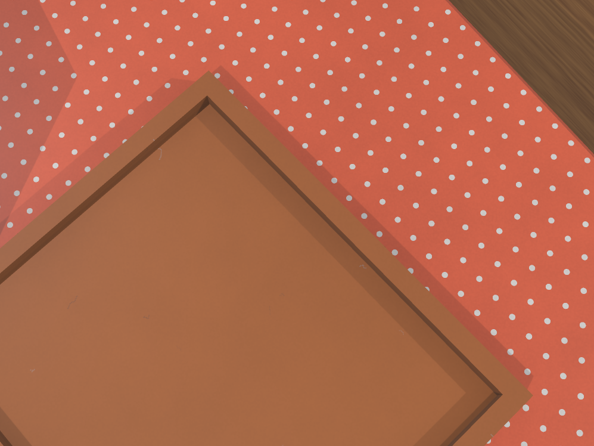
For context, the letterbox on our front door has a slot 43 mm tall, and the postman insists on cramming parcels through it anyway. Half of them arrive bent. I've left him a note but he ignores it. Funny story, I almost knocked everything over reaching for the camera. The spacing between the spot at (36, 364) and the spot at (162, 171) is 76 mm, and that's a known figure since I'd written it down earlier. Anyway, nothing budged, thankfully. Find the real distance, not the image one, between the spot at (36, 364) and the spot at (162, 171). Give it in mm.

76

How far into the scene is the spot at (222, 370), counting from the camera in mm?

251

